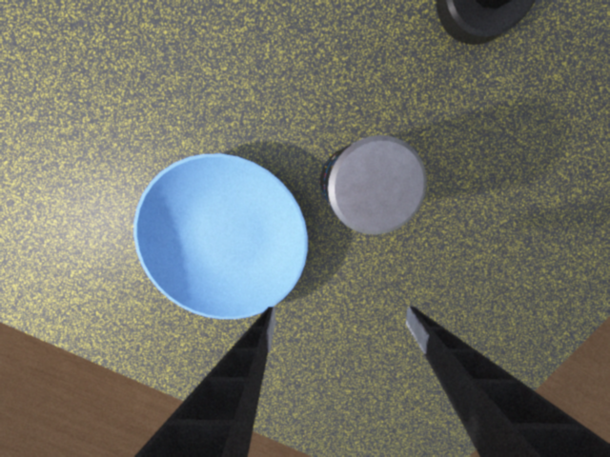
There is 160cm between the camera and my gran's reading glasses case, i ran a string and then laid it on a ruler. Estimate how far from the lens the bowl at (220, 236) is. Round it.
~30cm

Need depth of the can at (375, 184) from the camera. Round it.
~18cm

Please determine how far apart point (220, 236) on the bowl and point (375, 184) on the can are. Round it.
~20cm

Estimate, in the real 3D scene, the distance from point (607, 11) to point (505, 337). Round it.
~38cm

